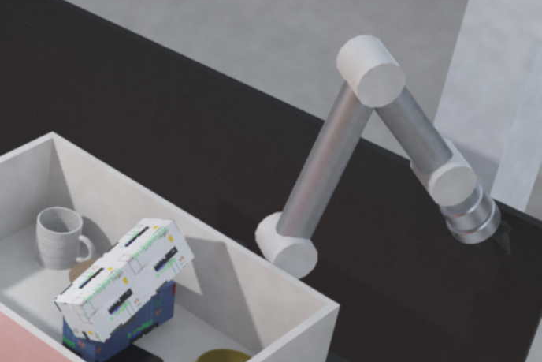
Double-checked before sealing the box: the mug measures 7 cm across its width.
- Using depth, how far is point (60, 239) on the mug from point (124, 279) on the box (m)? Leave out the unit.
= 0.21
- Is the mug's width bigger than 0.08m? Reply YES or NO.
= NO.
